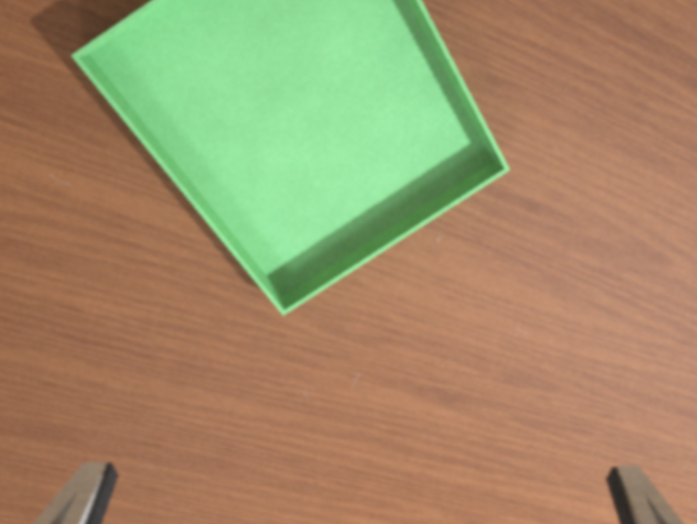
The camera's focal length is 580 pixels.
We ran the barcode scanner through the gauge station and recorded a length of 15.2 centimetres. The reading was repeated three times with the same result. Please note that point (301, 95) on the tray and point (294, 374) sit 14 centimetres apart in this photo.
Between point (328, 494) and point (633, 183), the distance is 23.6 centimetres.
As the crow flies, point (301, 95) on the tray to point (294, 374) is 14 centimetres.
